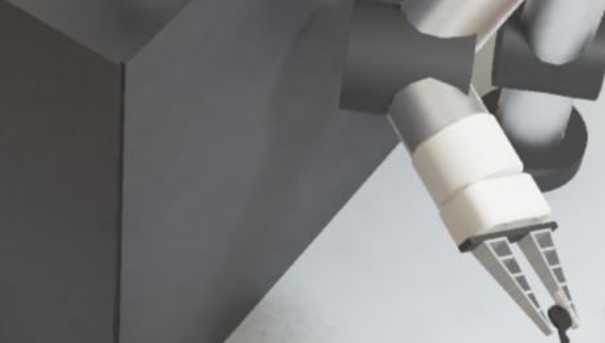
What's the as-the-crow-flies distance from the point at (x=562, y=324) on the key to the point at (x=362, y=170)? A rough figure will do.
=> 0.4 m
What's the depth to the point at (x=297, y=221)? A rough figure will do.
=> 1.7 m
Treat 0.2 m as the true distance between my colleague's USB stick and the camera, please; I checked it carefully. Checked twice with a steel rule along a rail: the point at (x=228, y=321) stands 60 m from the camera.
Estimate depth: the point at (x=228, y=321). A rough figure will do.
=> It looks closer to 1.7 m, so I'd double-check that 60 m.
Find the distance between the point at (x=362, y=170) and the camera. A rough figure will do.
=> 1.8 m
